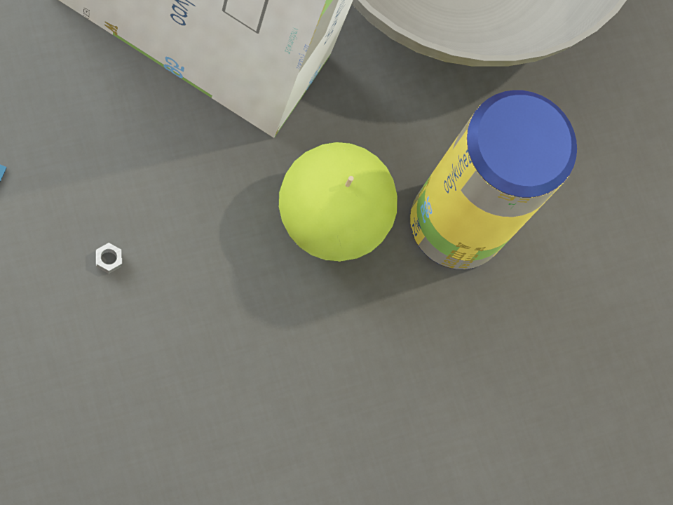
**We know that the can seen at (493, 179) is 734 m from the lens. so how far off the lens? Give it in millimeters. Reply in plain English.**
It looks closer to 734 mm, so I'd double-check that 734 m.

